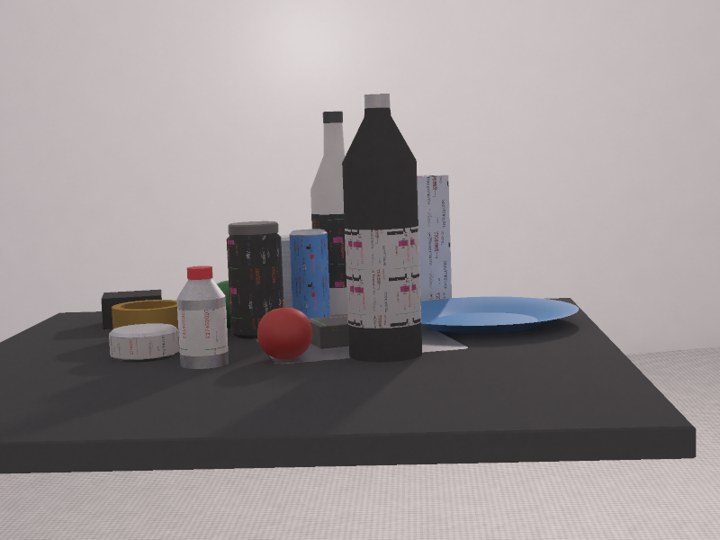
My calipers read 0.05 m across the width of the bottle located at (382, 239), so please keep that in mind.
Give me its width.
0.05 m
